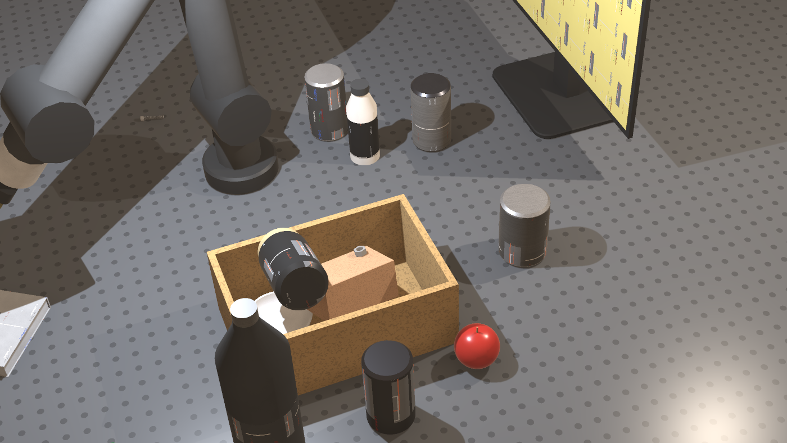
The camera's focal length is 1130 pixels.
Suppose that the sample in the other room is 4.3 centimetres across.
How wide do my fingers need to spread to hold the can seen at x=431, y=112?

About 6 centimetres.

